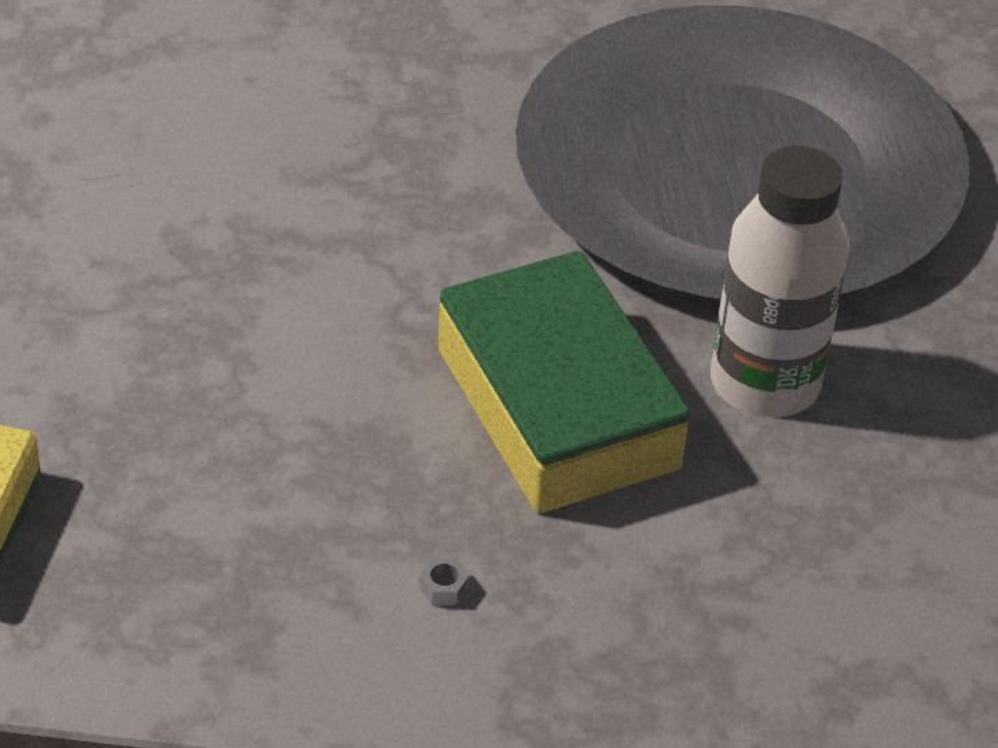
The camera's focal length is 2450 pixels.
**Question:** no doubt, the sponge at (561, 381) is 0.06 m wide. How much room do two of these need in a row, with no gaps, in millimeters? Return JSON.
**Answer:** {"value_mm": 120}

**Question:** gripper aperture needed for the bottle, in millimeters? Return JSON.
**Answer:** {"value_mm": 38}

